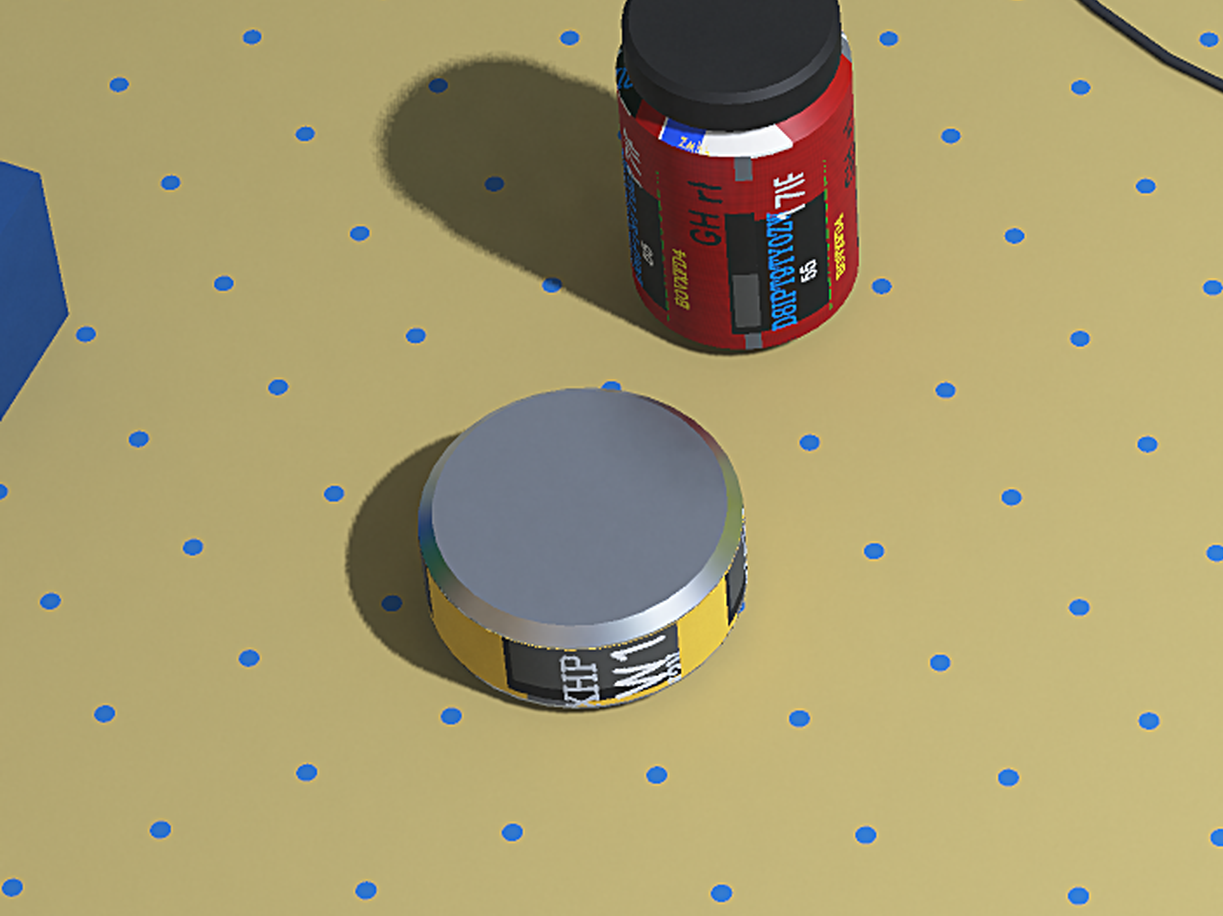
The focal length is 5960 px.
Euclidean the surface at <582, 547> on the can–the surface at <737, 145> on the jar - 0.11m
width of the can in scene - 0.08m
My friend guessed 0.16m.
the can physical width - 0.08m
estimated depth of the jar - 1.55m
